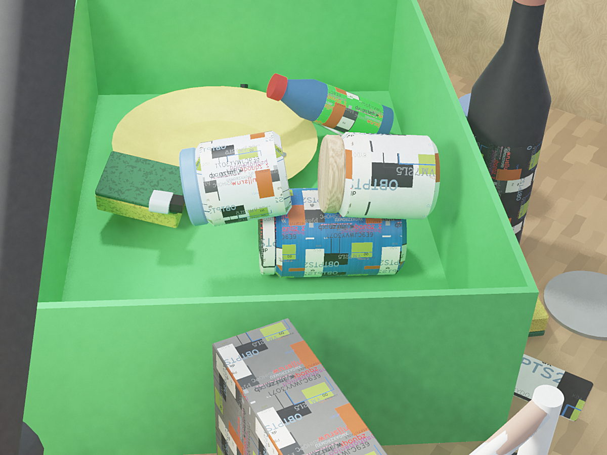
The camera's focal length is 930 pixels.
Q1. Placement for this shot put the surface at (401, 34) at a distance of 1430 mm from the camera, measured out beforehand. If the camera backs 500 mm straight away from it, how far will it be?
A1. 1930 mm.

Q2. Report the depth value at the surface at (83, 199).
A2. 1288 mm.

